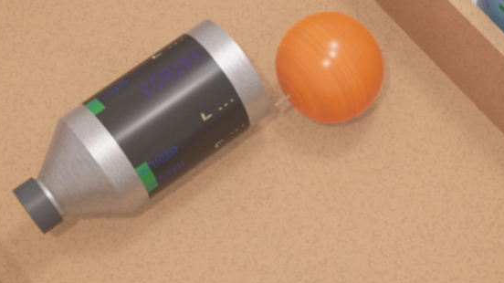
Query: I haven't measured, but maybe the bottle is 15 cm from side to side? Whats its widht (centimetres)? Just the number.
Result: 6.4
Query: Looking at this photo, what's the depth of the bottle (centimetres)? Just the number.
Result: 61.9
